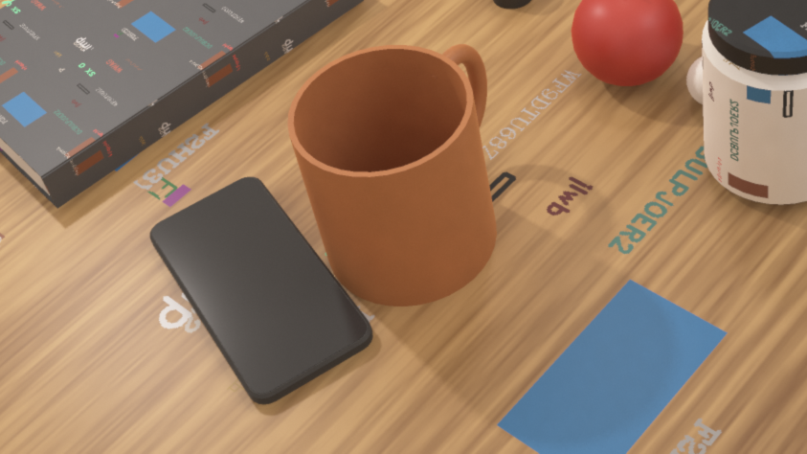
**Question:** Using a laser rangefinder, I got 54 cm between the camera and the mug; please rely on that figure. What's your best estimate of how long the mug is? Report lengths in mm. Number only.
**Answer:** 109

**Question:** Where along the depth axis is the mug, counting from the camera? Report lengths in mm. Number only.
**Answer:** 540

